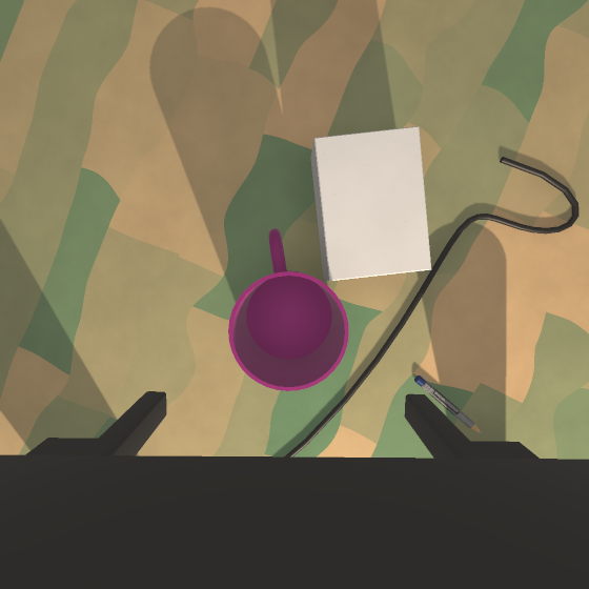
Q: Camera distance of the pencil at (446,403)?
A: 381 mm
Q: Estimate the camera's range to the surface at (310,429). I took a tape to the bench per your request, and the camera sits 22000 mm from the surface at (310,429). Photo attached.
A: About 389 mm, going by the photo. Is 22000 mm a typo?
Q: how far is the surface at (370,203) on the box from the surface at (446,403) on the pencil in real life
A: 212 mm
